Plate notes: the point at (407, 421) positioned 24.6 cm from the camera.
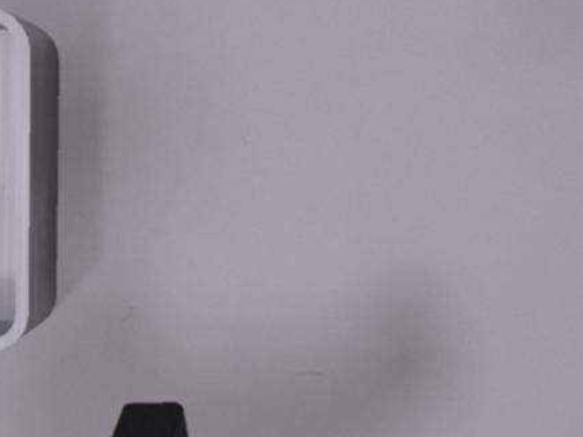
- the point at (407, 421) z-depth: 24.6 cm
